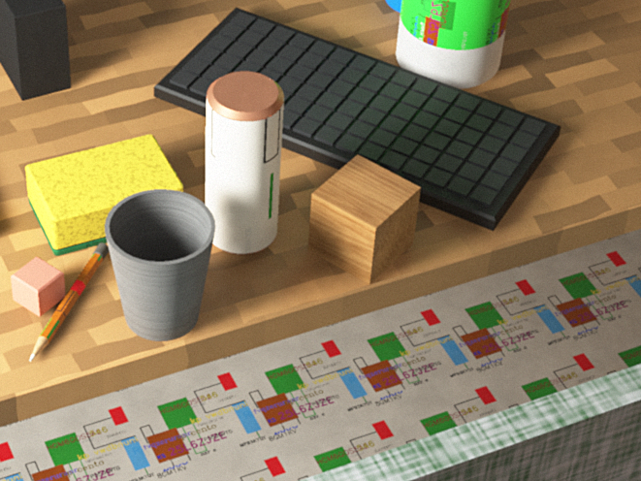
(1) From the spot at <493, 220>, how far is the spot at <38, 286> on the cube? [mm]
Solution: 339 mm
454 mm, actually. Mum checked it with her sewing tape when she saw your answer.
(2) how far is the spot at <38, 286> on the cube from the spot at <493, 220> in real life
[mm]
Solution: 454 mm
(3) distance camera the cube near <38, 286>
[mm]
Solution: 1455 mm
